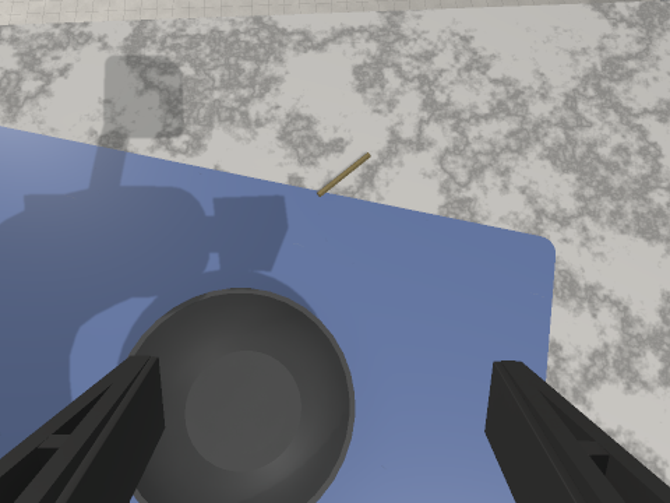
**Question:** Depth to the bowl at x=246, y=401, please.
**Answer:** 31.7 cm

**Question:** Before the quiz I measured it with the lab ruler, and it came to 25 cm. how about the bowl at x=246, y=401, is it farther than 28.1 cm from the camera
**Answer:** No

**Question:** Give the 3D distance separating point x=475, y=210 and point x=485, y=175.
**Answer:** 2.3 cm

